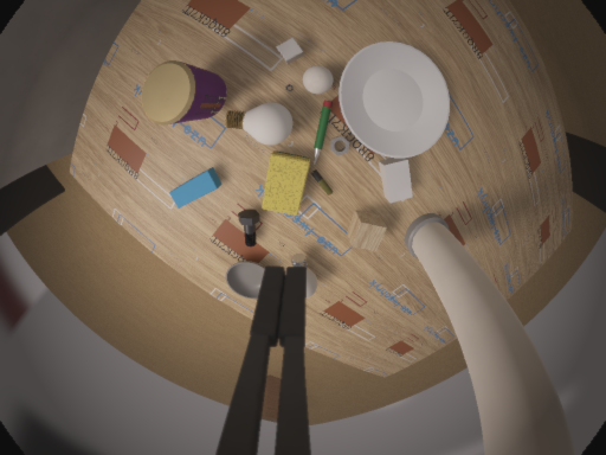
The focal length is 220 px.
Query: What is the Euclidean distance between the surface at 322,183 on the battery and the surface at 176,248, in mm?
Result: 316
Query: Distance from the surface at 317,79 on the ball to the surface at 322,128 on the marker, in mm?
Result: 71
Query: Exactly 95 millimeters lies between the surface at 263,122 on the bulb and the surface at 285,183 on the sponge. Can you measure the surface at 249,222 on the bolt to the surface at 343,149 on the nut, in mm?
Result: 178
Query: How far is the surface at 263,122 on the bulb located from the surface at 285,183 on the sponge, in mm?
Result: 95
